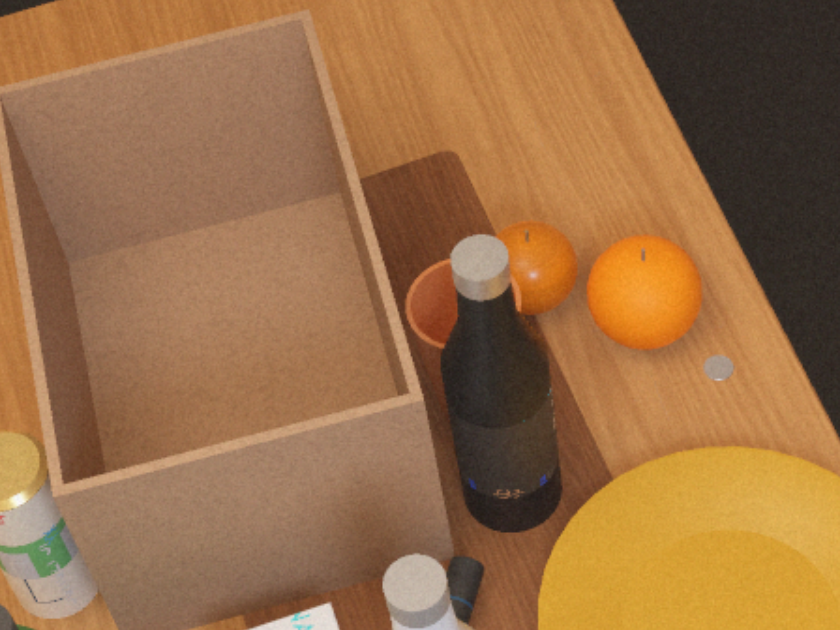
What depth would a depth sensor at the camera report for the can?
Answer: 114.3 cm
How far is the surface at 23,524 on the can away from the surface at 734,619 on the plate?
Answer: 40.4 cm
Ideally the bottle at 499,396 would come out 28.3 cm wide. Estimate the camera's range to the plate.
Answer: 118.6 cm
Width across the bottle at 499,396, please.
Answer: 5.7 cm
